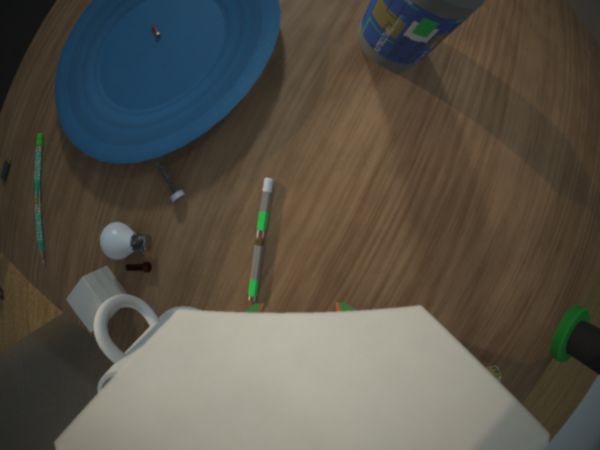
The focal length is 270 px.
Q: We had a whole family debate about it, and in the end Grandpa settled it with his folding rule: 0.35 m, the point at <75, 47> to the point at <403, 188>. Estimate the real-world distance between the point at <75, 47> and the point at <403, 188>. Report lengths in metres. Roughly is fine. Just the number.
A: 0.35
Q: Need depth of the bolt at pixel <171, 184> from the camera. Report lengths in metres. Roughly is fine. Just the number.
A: 0.2
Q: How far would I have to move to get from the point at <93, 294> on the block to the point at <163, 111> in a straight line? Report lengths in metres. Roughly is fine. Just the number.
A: 0.16
